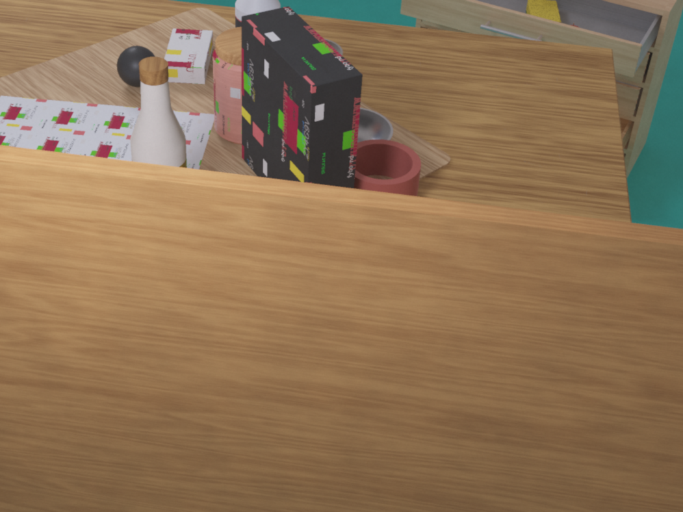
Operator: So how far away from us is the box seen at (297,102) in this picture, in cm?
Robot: About 122.2 centimeters
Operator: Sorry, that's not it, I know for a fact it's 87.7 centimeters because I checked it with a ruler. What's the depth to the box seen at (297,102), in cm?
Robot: 87.7 centimeters
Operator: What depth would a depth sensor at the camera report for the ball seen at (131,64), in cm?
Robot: About 107.6 centimeters
